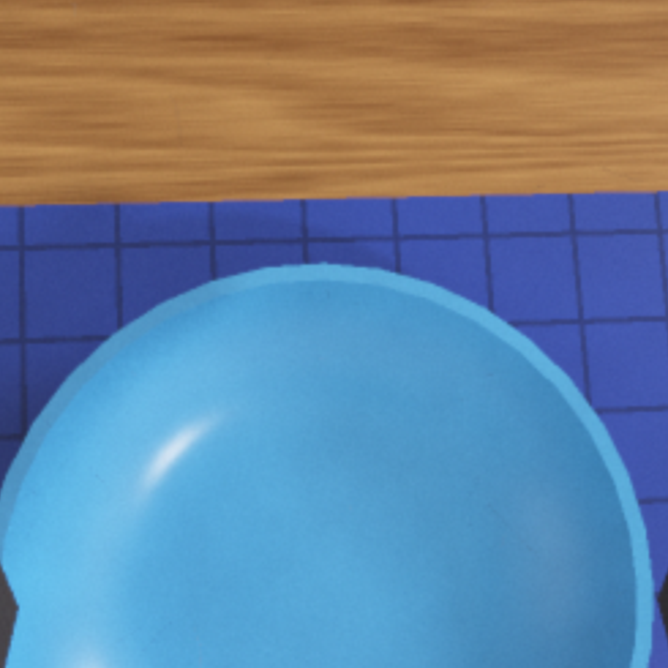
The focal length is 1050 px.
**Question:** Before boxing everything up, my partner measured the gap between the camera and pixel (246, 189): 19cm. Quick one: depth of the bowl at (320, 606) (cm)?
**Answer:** 17.3 centimeters

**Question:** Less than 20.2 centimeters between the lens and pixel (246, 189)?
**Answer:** Yes

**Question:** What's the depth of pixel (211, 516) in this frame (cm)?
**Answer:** 17.4 centimeters

